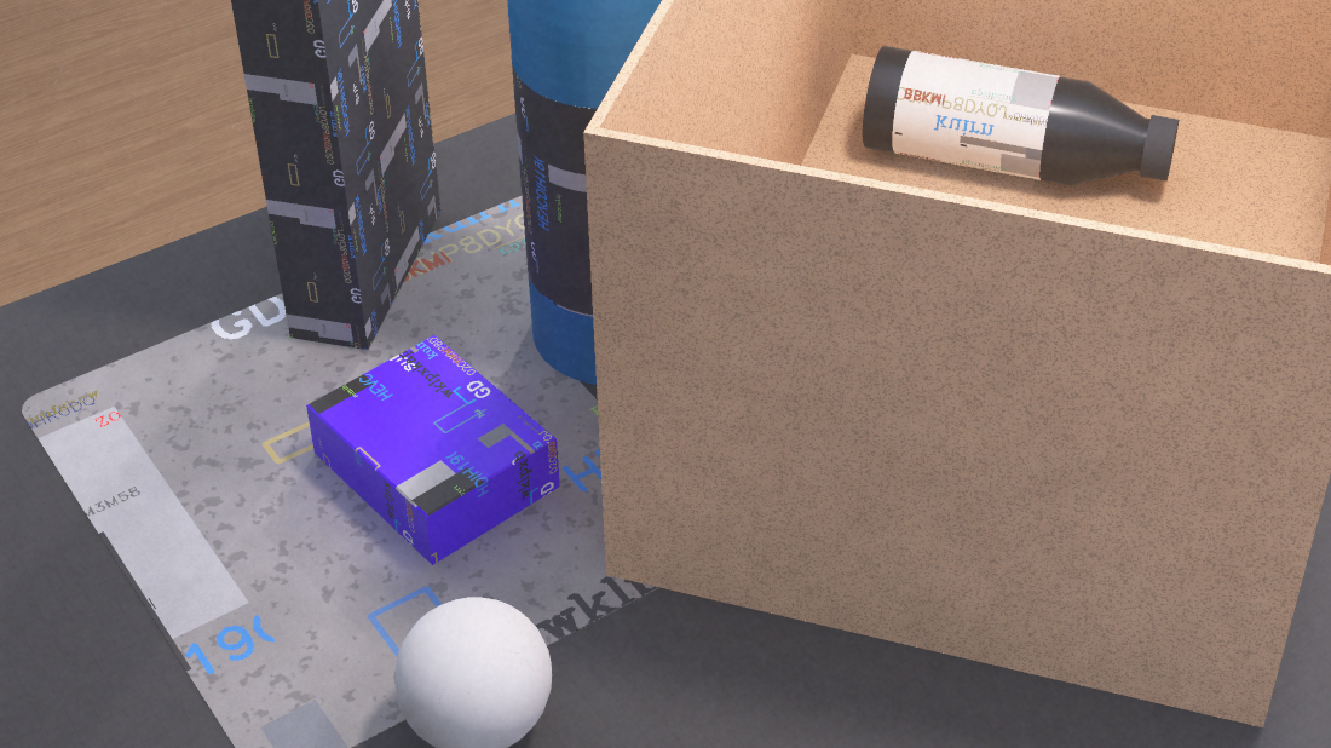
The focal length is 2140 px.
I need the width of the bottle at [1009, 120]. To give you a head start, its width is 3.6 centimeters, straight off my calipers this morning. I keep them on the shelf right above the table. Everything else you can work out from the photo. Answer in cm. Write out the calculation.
True span = 3.6 cm (from the question)
Answer: 3.6 cm
